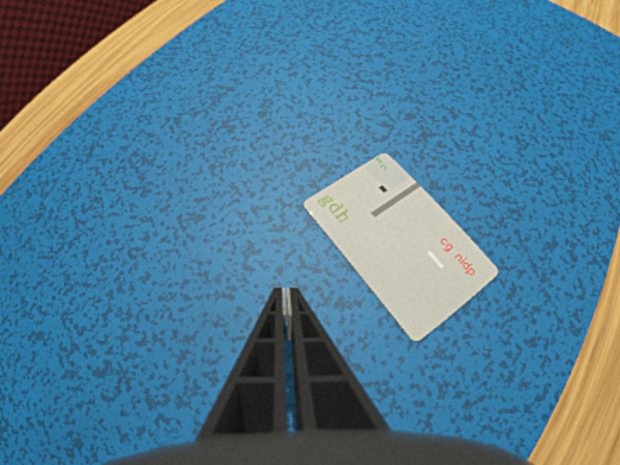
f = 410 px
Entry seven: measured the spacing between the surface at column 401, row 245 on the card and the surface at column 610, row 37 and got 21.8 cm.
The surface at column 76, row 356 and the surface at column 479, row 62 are 21.9 cm apart.
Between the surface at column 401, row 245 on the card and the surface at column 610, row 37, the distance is 21.8 cm.
